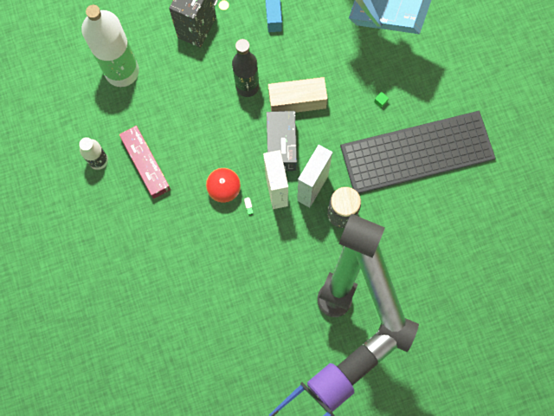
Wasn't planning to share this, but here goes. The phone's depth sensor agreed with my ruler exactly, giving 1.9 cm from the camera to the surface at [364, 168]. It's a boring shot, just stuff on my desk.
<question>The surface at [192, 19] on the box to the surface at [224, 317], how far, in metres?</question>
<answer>~0.71 m</answer>
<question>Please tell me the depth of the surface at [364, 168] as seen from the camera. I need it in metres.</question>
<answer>I think there's been a mix-up: it looks like 1.92 m, not 1.9 cm.</answer>
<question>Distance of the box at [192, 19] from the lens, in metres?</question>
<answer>~1.88 m</answer>
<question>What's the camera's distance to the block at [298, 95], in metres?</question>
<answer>~1.92 m</answer>
